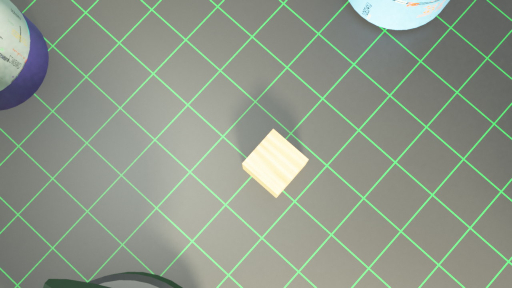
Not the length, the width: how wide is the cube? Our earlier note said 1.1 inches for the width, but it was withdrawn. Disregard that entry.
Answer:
1.3 inches
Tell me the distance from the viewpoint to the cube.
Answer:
17 inches
